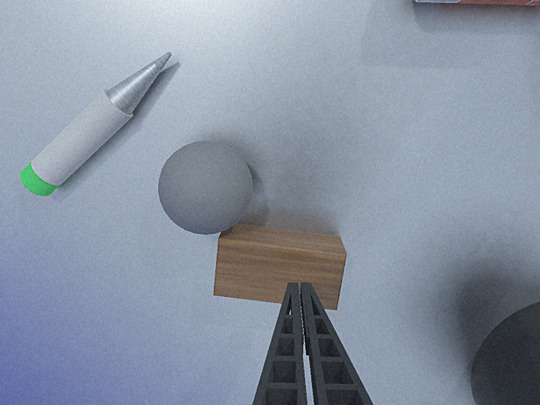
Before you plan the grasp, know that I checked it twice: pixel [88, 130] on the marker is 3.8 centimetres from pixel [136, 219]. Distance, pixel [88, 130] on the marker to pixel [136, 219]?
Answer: According to the information above, 3.8 centimetres.
